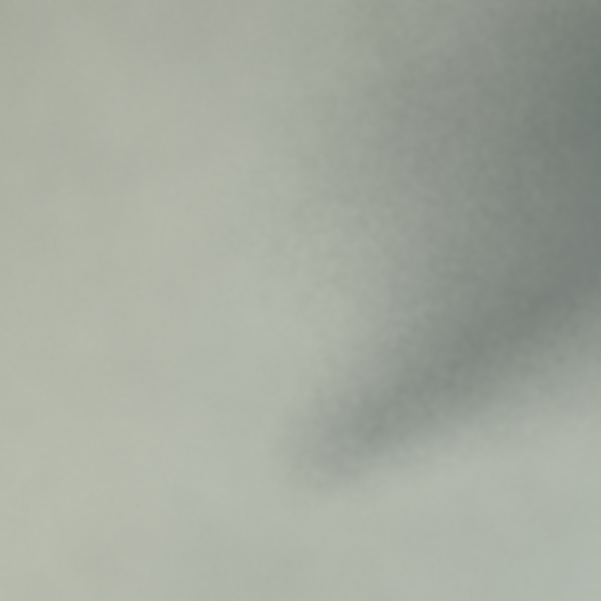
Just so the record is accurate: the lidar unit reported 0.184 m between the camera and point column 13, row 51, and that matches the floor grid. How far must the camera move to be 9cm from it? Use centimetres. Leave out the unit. 9.4
